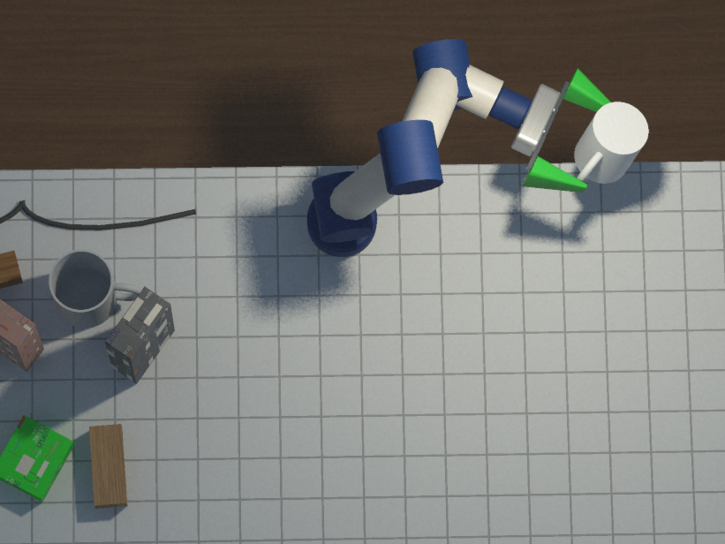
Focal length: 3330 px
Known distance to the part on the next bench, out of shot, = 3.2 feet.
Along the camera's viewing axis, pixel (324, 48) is 17 feet out.
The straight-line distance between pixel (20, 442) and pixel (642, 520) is 3 feet.
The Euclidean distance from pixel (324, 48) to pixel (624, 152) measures 3 feet.
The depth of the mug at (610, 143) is 14 feet.
